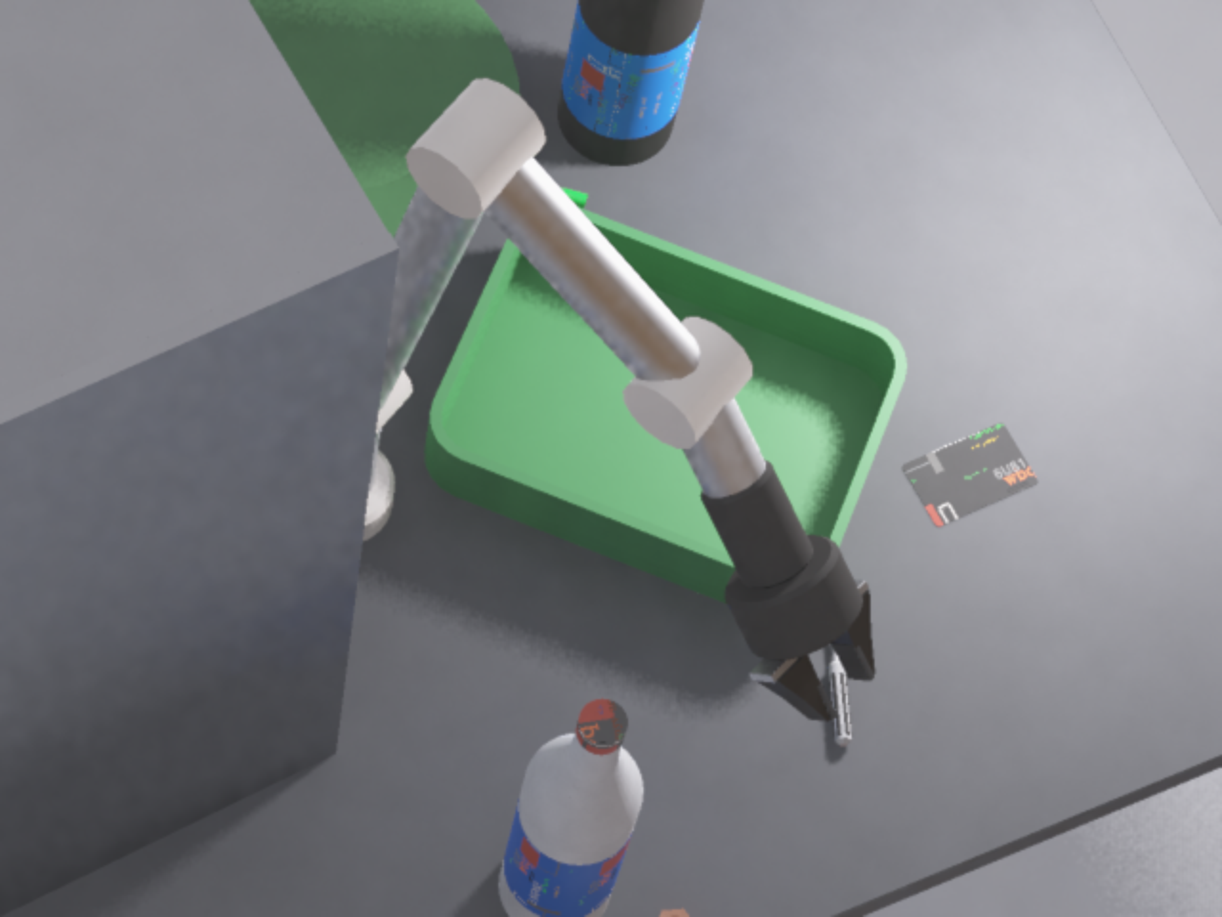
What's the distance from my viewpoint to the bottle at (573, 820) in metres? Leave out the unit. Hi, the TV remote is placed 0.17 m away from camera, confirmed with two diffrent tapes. 2.31
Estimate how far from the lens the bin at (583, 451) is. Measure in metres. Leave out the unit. 2.65
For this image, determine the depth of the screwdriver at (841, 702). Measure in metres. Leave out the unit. 2.57
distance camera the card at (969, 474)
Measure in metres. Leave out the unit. 2.68
